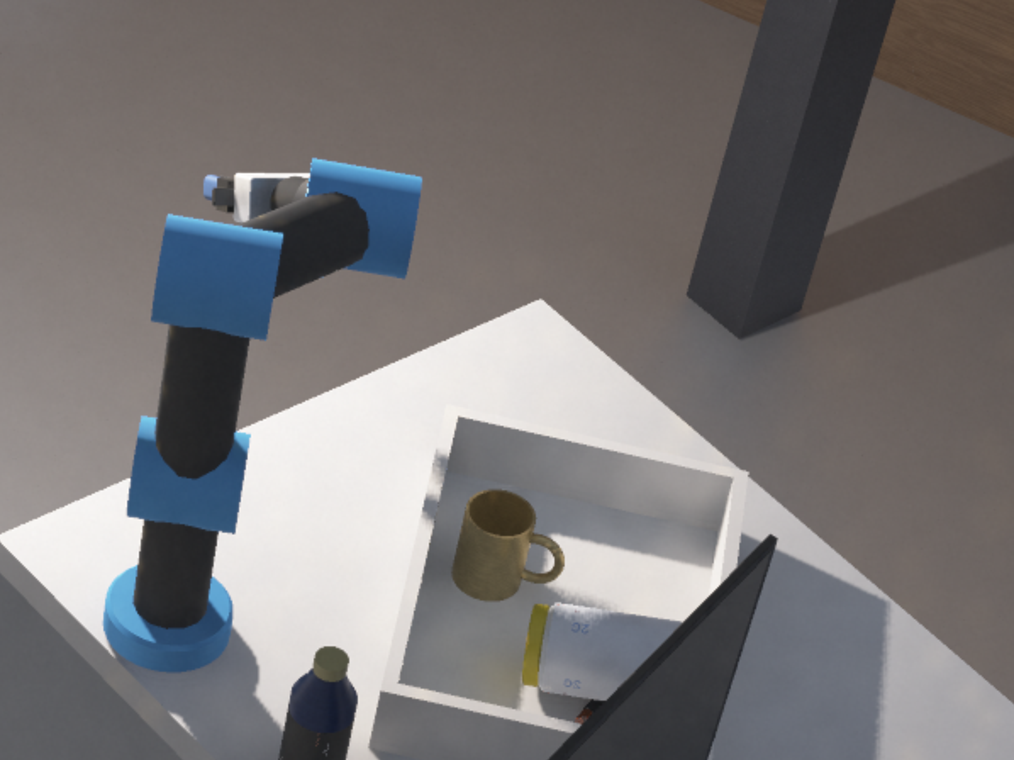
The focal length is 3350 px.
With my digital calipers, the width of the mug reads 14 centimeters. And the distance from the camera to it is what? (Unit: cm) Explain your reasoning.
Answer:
True size ≈ 14.0 cm (as stated)
Endpoints: (460, 537), (563, 561)
Apparent size = sqrt((563 - 460)^2 + (561 - 537)^2) = 106 px
Depth = focal length * true size / apparent size = 3350 * 14.0 / 106 = 442.5 cm
